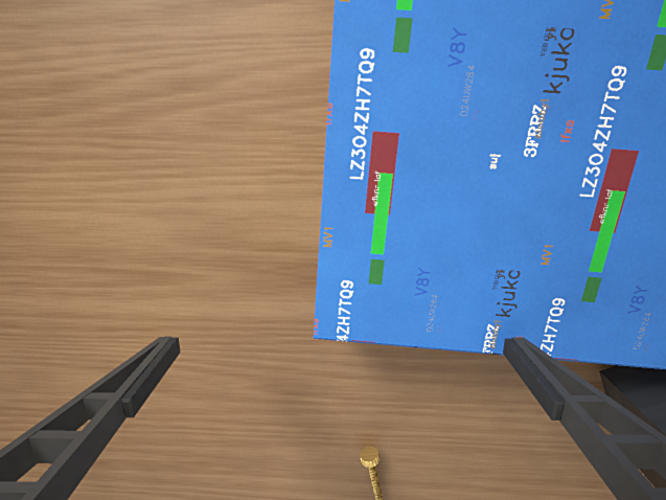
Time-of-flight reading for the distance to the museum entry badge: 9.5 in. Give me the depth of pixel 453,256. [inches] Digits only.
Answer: 3.8
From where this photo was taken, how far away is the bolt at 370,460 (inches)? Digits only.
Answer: 5.6
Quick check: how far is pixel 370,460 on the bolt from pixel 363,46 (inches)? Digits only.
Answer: 5.3
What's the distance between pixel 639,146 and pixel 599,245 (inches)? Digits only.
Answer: 0.9
